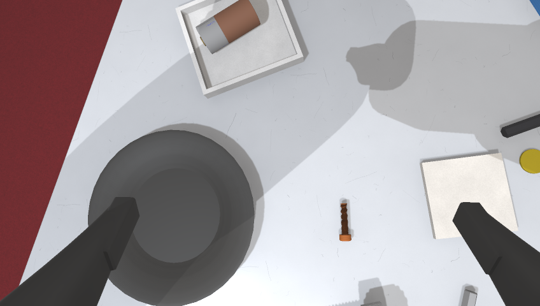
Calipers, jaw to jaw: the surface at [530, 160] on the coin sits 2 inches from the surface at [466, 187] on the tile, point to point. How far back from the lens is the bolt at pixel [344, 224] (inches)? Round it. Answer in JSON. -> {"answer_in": 10}
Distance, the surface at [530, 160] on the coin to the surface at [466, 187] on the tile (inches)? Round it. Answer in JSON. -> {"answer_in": 2}
